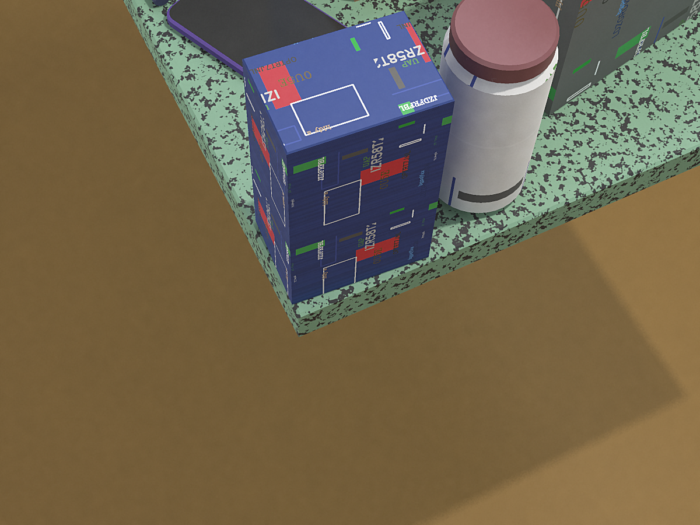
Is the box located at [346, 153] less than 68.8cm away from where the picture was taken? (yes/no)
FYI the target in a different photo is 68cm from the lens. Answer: Yes
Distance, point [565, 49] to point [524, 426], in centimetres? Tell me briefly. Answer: About 86.8cm apart.
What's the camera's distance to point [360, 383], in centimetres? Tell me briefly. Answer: About 154.7cm from the camera.
